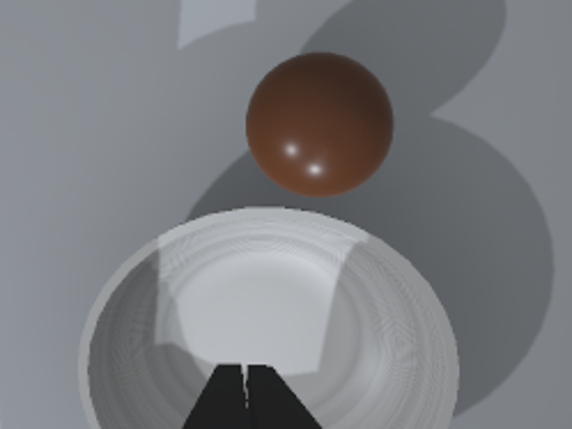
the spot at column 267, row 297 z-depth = 22.2 cm
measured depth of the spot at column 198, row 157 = 20.7 cm
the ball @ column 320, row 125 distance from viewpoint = 16.6 cm
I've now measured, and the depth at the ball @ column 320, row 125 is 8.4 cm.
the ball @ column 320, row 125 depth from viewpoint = 8.4 cm
